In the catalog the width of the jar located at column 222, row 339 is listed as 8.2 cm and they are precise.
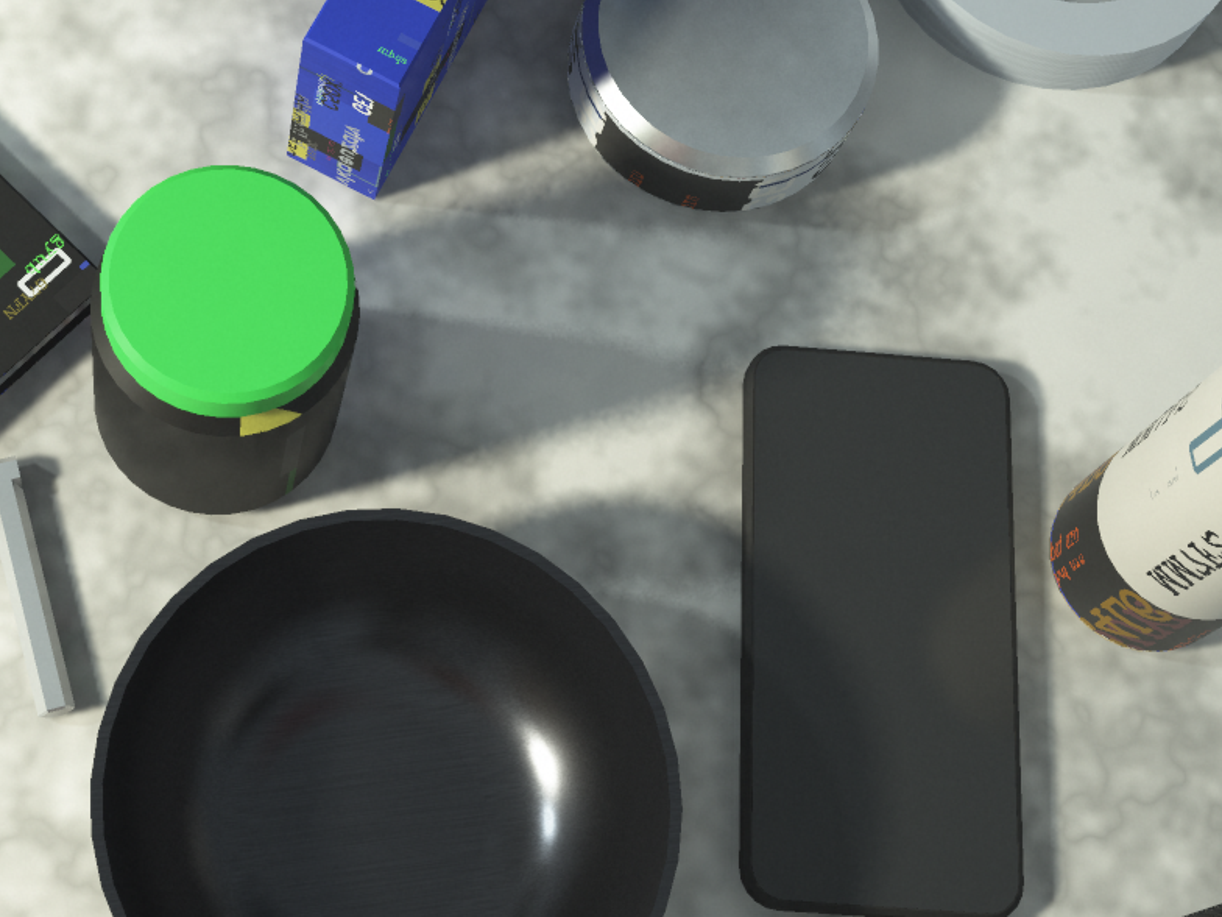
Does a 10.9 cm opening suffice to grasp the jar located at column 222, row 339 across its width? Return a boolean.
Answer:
True
